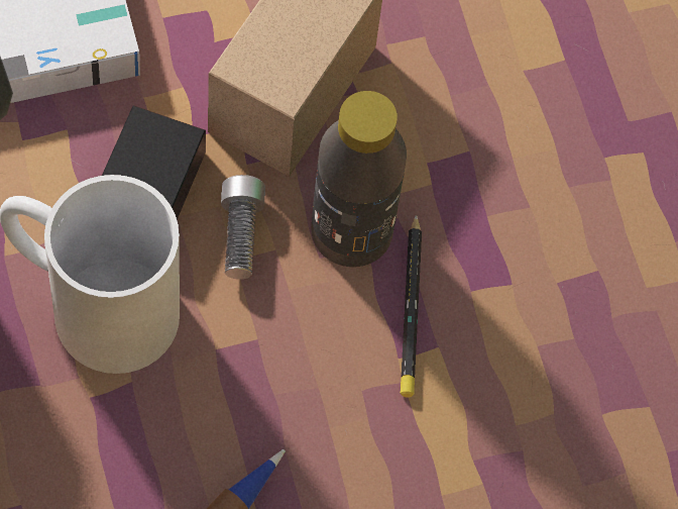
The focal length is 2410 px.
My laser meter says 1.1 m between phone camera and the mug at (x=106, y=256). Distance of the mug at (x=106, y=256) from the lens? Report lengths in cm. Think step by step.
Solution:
Distance from the camera ≈ 110.0 cm (given)
So the depth is 110.0 cm.
